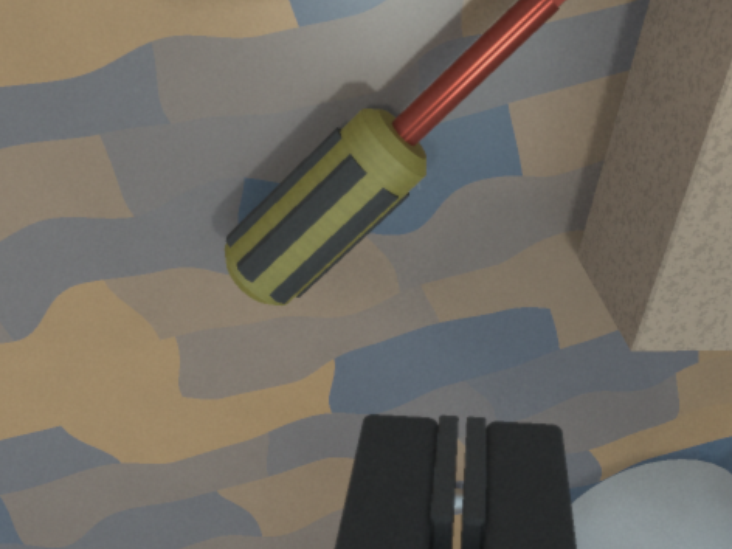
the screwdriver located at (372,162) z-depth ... 7.8 inches
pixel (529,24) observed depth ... 7.4 inches
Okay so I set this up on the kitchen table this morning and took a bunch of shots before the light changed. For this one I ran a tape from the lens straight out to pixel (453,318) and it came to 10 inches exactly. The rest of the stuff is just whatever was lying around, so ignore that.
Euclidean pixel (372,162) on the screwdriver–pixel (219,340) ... 3.1 inches
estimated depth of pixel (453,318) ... 10 inches
